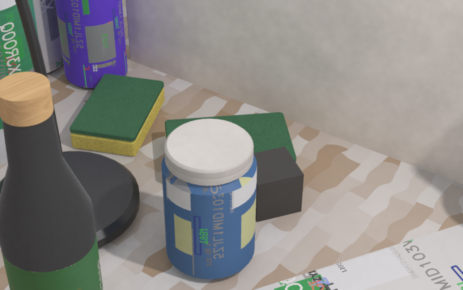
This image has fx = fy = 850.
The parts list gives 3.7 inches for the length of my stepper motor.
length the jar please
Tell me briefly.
About 4.9 inches.
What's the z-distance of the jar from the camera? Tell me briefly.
Maybe 24.3 inches.
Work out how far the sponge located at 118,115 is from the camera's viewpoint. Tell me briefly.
Roughly 32 inches.
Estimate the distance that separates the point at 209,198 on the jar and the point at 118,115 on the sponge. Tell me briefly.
Around 8.9 inches, point to point.
